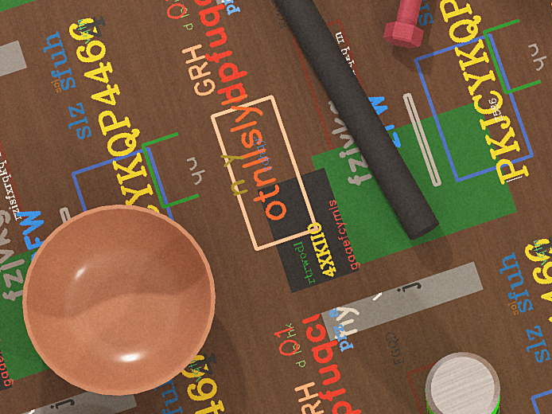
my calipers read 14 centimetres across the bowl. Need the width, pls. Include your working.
True size = 14.0 cm (as stated)
There's nothing to calculate: the width is 14.0 cm.
